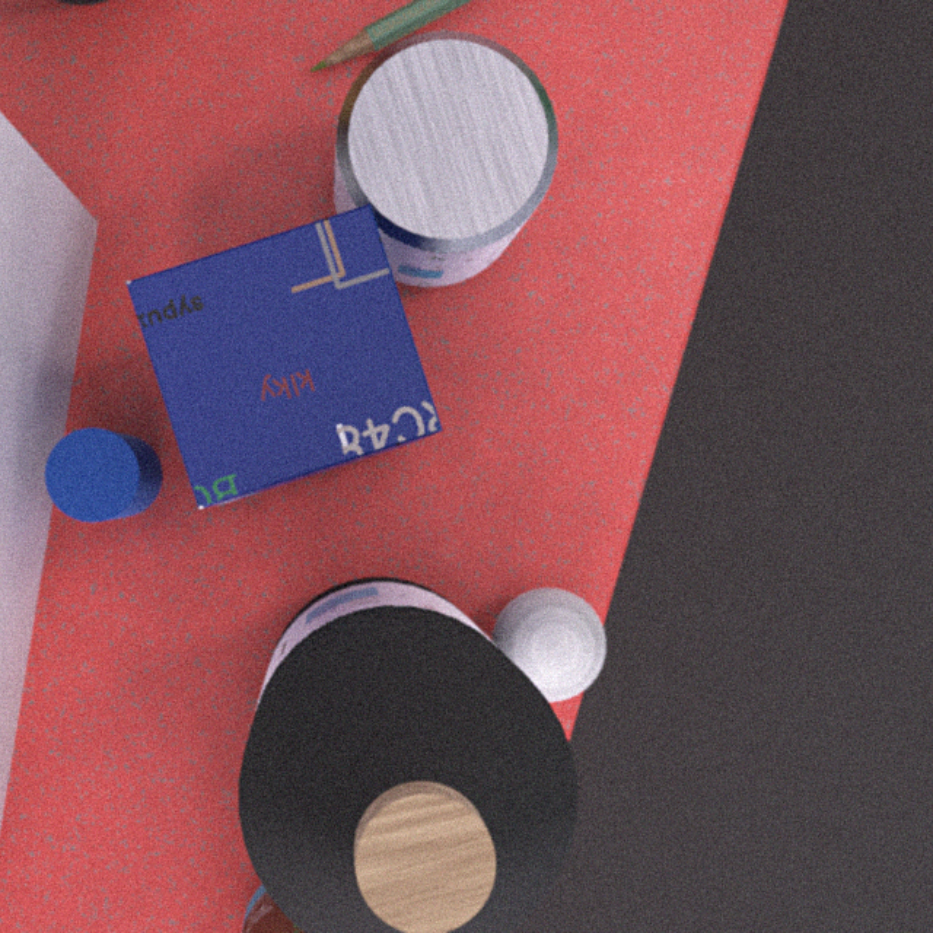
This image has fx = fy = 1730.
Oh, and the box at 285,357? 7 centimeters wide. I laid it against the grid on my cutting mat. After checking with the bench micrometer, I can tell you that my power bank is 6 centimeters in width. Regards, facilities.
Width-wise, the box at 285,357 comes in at 7 centimeters.
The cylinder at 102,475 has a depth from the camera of 58 centimeters.
